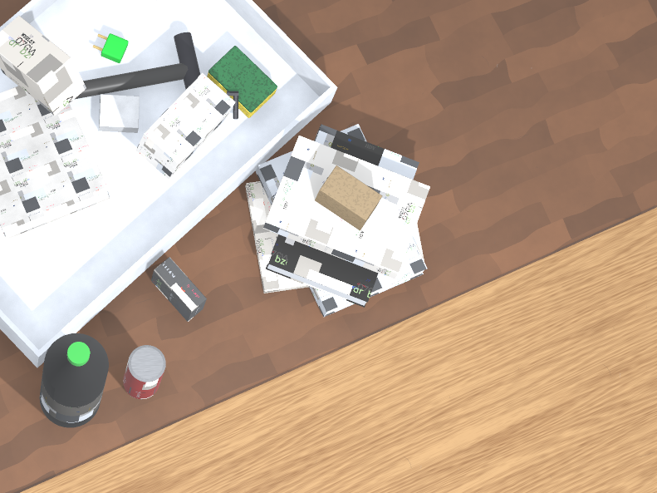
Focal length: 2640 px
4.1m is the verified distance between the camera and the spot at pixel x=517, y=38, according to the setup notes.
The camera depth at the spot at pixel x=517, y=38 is 4.1m.
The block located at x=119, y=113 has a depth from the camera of 3.96m.
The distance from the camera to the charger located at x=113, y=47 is 3.98m.
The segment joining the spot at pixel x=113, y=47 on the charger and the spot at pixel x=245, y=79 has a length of 0.2m.
